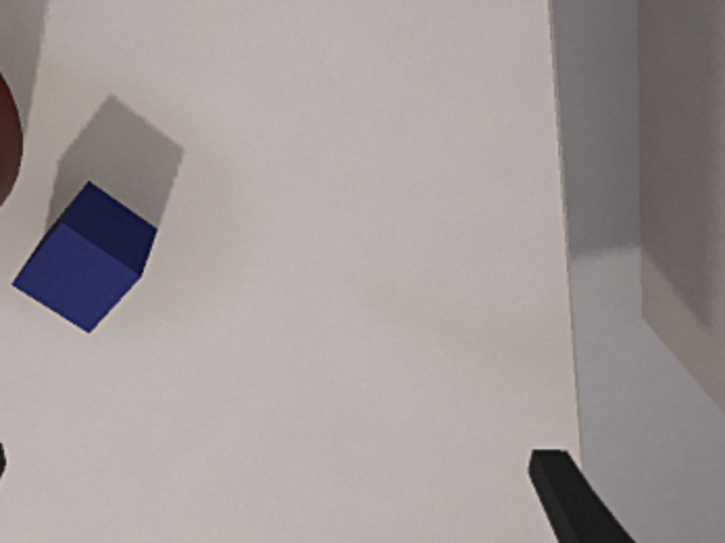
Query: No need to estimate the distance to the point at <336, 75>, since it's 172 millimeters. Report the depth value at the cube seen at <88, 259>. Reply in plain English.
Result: The range from the camera to the cube seen at <88, 259> is 165 millimeters.
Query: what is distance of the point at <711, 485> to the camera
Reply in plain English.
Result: The distance from the camera to the point at <711, 485> is 1263 millimeters.
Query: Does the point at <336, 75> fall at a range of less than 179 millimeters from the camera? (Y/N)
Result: Y
